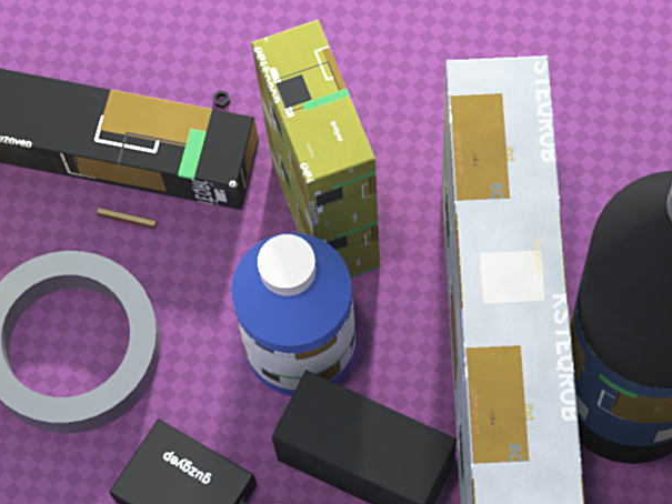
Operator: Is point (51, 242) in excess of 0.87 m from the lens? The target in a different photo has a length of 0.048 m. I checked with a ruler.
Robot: yep
